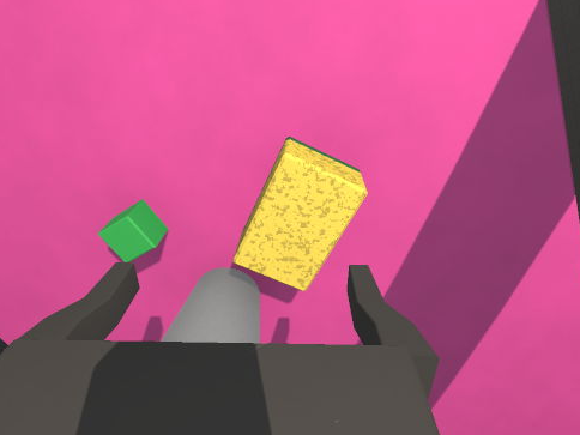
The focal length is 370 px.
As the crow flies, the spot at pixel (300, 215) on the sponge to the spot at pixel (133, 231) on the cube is 0.118 meters.
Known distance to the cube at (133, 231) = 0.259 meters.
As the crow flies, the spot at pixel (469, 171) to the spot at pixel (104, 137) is 0.253 meters.
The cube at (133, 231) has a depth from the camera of 0.259 meters.
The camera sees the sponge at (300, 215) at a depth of 0.237 meters.
